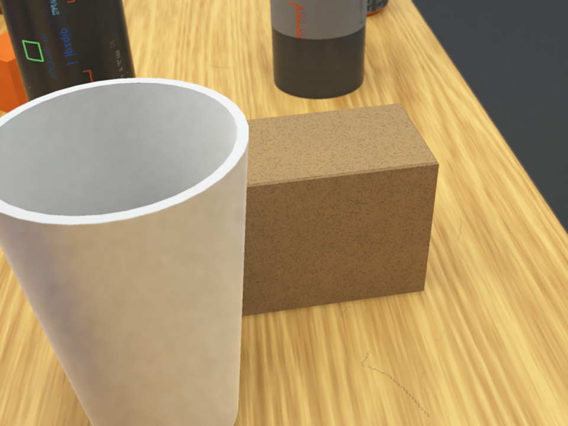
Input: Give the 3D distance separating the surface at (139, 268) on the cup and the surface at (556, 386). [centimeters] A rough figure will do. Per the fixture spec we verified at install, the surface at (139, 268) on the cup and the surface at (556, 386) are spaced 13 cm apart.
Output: That's given as 13 cm.
